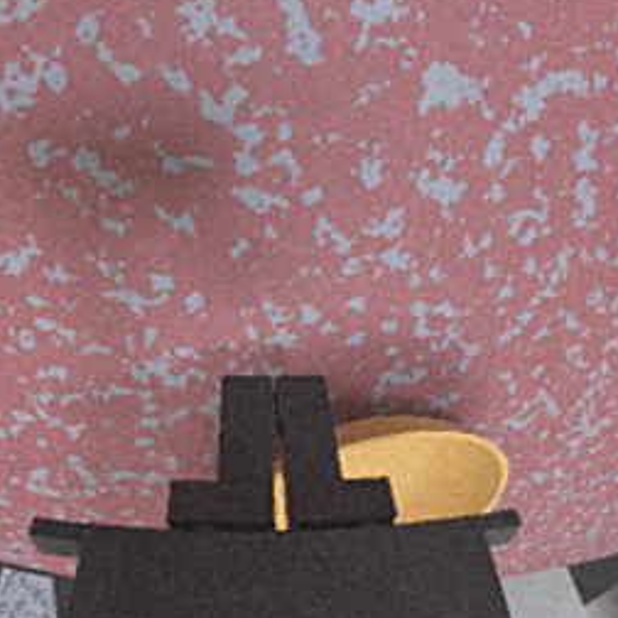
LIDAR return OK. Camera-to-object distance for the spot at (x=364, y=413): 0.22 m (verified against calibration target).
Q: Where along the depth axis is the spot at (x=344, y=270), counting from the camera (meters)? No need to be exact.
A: 0.17
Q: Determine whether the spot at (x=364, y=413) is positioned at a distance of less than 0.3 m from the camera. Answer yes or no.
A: yes
